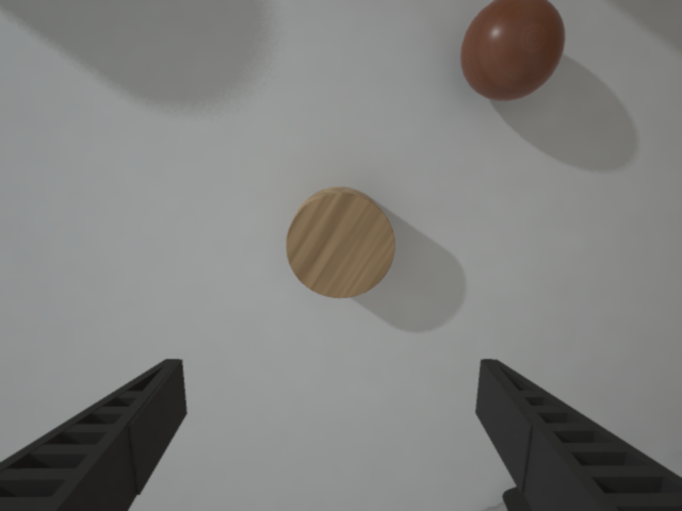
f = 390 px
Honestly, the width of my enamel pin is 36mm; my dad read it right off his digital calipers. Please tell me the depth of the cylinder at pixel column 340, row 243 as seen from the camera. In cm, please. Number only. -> 17.9
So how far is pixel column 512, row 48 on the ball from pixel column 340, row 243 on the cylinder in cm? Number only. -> 10.1
